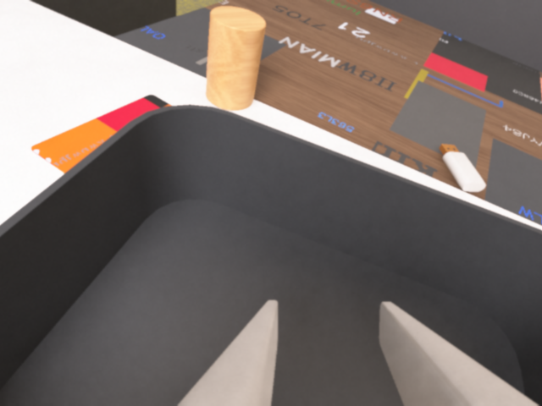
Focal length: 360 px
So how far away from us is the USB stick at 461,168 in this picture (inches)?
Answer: Close to 9.9 inches.
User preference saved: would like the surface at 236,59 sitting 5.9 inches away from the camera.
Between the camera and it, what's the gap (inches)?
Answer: Roughly 9.1 inches.
